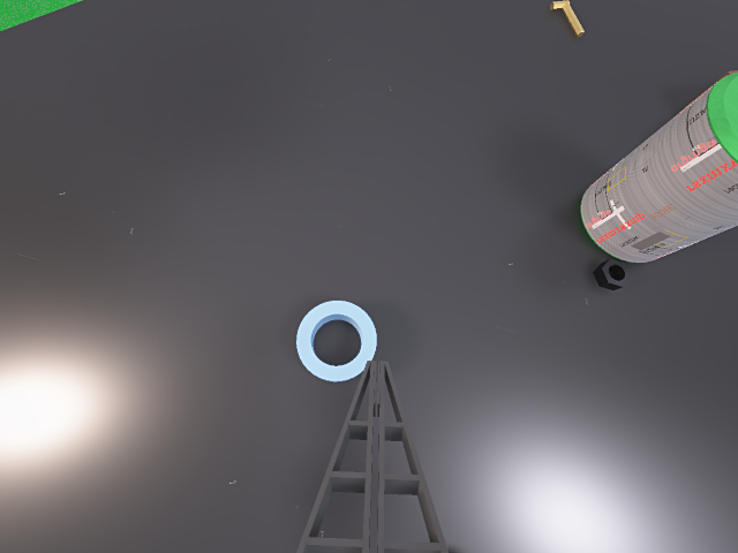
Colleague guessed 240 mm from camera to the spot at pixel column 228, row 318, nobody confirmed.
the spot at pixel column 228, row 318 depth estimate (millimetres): 236
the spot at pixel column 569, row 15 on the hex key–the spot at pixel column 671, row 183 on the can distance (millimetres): 245
